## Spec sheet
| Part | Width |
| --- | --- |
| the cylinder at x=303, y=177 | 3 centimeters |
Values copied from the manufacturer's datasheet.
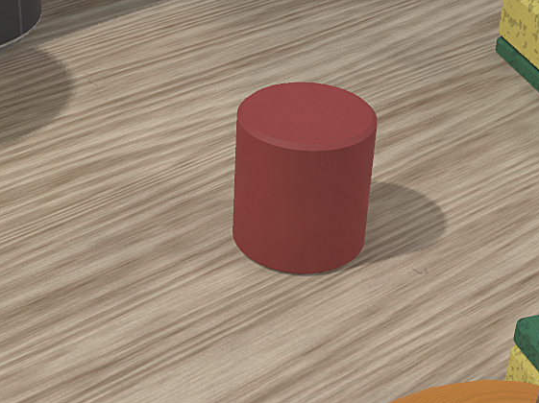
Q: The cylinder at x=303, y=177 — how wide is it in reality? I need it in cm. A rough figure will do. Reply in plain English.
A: Edge to edge, the cylinder at x=303, y=177 spans 3 centimeters.
